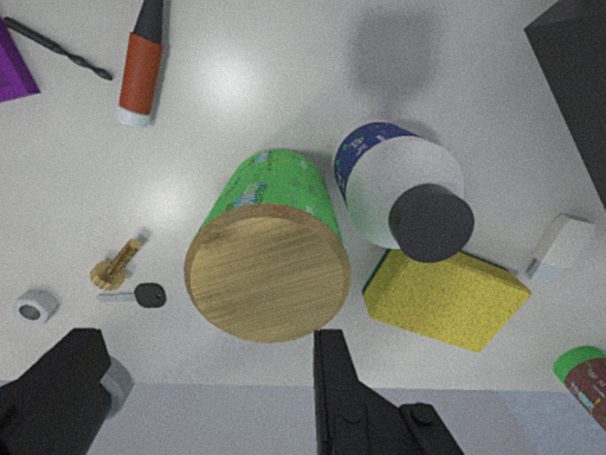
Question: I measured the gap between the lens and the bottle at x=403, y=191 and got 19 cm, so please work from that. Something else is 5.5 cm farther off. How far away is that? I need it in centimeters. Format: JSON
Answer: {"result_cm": 24.5}

